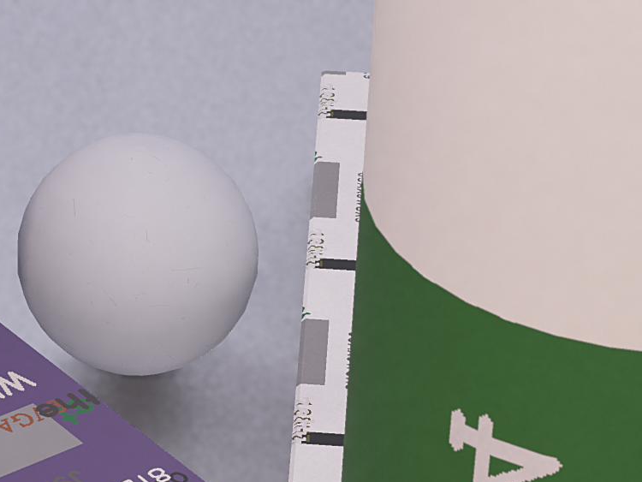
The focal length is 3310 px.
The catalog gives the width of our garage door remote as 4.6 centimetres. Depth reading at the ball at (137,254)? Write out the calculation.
Real size ≈ 4.7 cm
Edge pixels: (52, 340), (222, 169)
Apparent size = √((222 − 52)² + (340 − 169)²) = 241 px
Distance = focal length × real size ÷ apparent size = 3310 × 4.7 ÷ 241 = 64.6 cm
